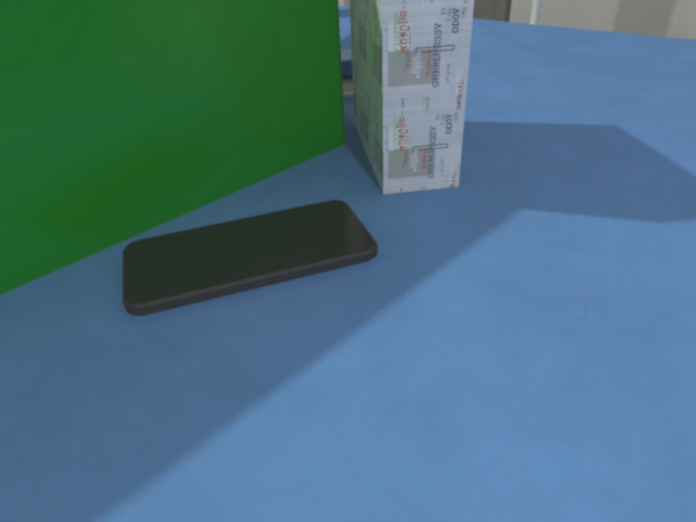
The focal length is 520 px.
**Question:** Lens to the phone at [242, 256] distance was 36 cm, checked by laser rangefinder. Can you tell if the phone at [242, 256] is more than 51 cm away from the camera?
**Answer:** No.

